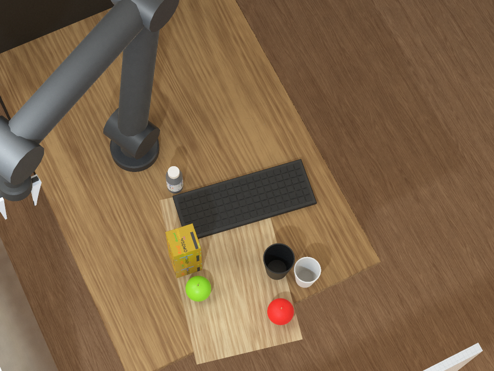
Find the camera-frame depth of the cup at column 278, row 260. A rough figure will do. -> Maybe 2.6 m.
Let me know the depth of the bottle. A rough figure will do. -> It's roughly 2.6 m from the lens.
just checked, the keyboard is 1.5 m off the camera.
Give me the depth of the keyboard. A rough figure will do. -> 1.5 m, as you mentioned.
